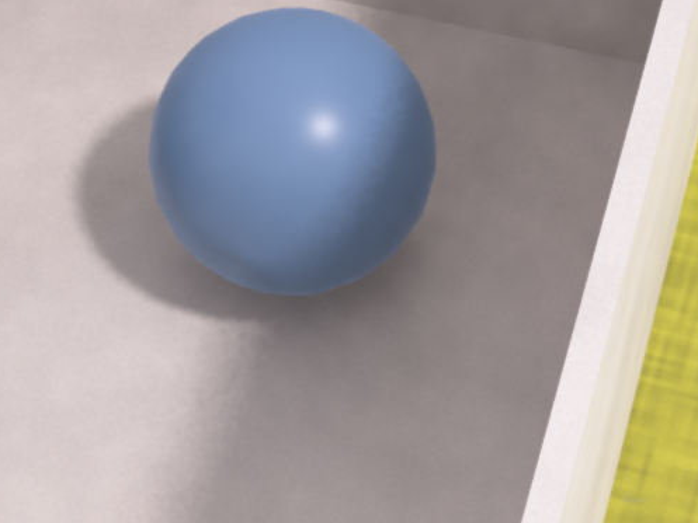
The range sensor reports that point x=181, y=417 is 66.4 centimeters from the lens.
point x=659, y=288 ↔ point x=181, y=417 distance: 13.9 centimeters
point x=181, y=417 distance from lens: 66.4 centimeters
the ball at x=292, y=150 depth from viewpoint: 63 centimeters
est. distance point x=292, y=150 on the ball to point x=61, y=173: 11.1 centimeters
